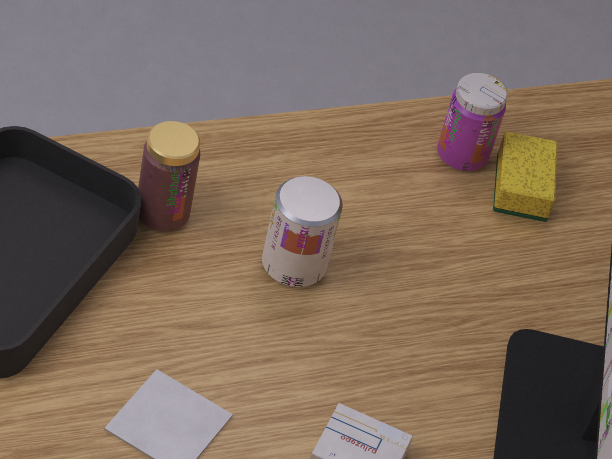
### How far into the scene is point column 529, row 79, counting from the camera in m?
3.39 m.

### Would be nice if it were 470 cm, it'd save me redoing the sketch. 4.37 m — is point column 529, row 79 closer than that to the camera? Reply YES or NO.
YES.

